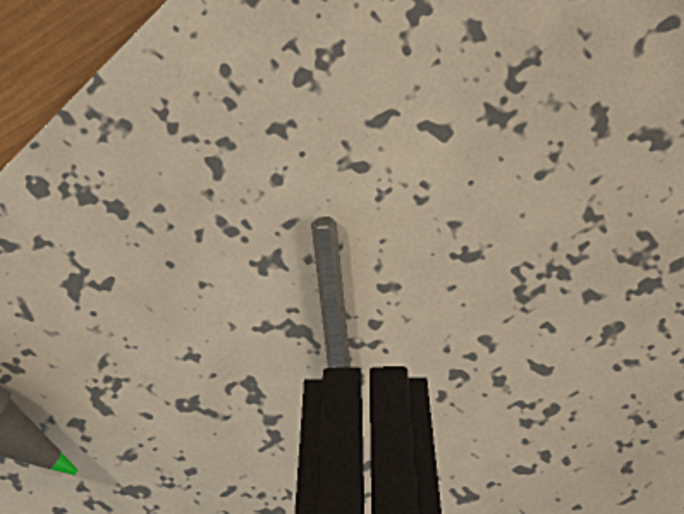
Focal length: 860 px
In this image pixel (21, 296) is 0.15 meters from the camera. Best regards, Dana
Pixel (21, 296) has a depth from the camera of 0.15 meters.
